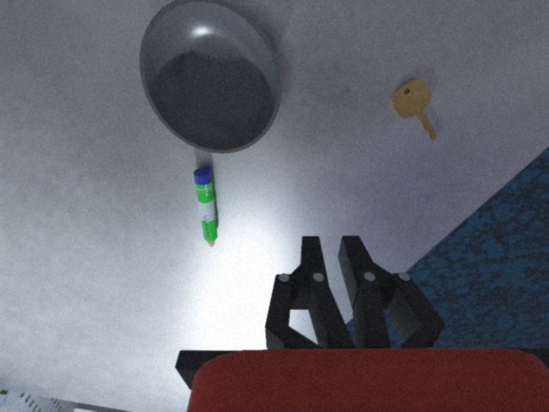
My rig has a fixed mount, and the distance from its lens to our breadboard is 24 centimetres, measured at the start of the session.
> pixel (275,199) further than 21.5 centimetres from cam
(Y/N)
Y.
